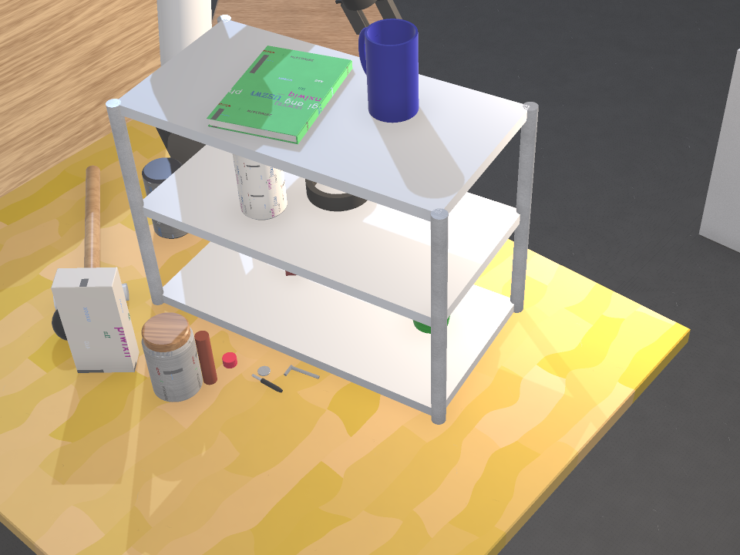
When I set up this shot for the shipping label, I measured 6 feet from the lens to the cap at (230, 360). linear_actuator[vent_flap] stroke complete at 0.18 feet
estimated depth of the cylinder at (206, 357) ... 5.8 feet.
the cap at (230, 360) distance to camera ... 6 feet.
